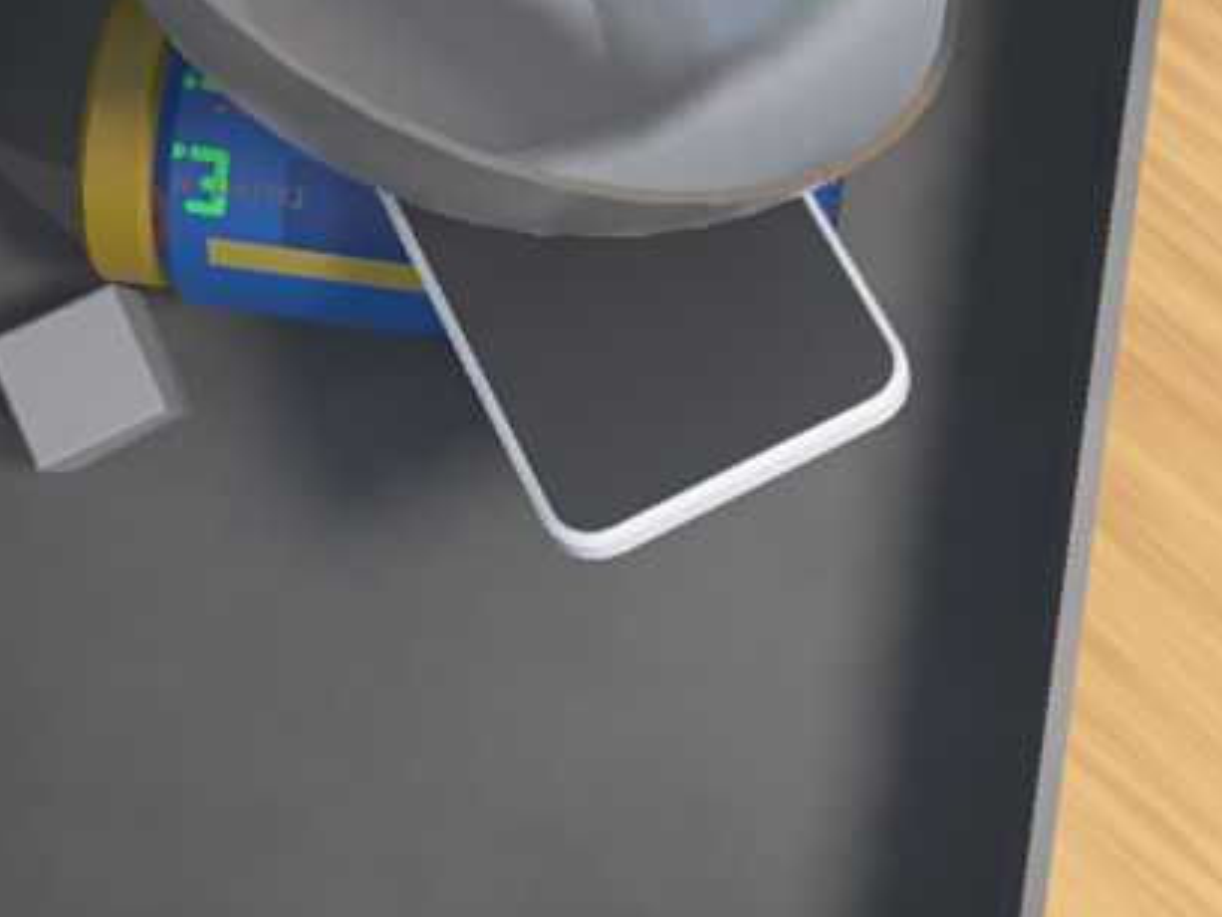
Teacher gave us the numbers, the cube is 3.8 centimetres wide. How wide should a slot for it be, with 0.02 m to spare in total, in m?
That comes to 0.058 m.
